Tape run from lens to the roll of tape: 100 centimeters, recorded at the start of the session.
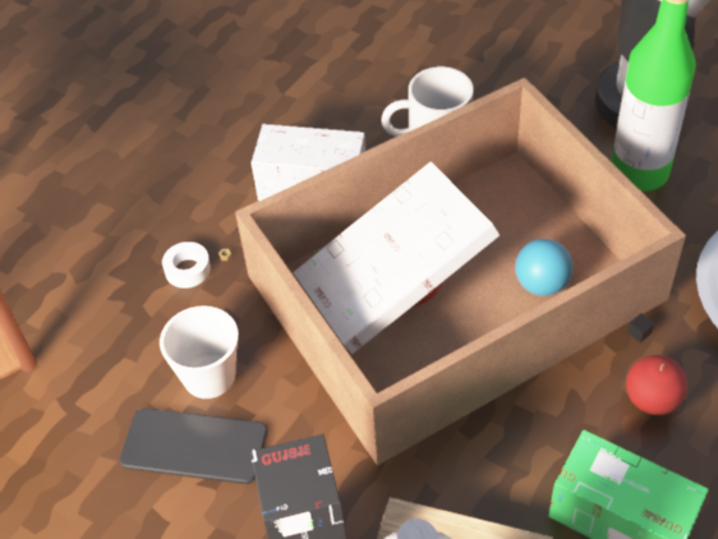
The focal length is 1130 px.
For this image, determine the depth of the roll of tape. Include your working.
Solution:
Depth = 100.0 cm (your figure)
No estimate is needed, so the answer is 100.0 cm.
